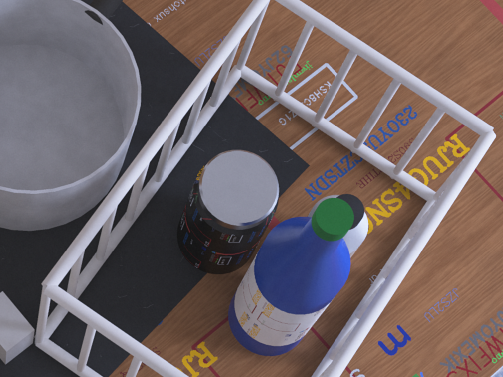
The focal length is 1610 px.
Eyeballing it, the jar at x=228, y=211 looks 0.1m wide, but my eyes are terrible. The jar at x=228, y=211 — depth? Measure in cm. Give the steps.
Actual span ≈ 7.3 cm
Endpoints: (189, 193), (264, 230)
Span in the image = √((264 − 189)² + (230 − 193)²) = 84 px
Depth = focal length × actual span / span in the image = 1610 × 7.3 / 84 = 139.9 cm
